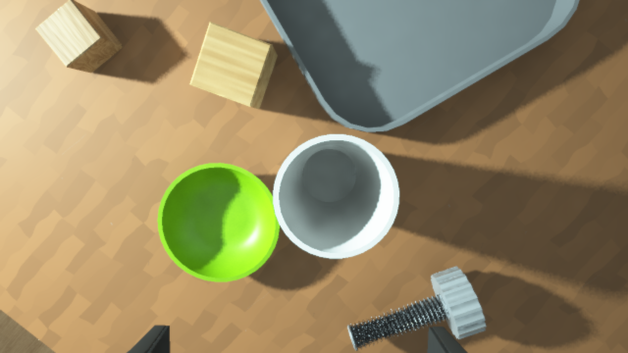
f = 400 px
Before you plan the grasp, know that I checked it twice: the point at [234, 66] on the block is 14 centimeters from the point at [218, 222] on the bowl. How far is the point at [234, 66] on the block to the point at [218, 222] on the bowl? As the crow flies, the point at [234, 66] on the block to the point at [218, 222] on the bowl is 14 centimeters.
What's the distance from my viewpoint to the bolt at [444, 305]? Along the camera's viewing axis, the bolt at [444, 305] is 33.8 centimeters out.
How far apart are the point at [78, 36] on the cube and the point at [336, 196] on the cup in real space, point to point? From the point at [78, 36] on the cube to the point at [336, 196] on the cup it is 24.2 centimeters.
